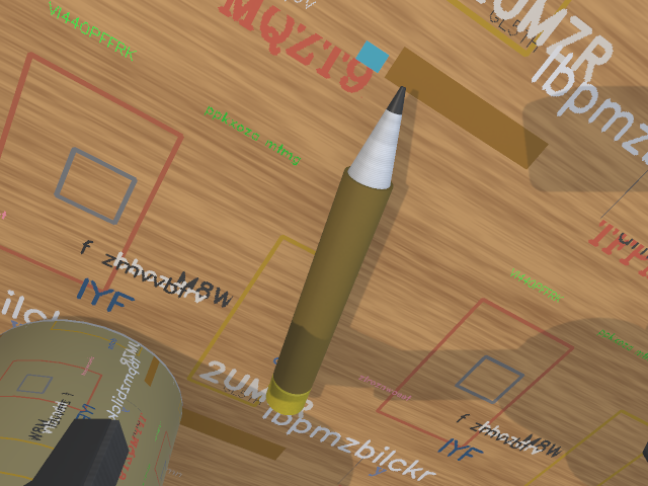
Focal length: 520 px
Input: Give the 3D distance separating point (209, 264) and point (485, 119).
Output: 96 mm
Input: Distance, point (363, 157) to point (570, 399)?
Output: 135 mm
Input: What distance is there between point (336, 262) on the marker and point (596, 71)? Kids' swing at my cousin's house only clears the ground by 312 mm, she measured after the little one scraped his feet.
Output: 88 mm
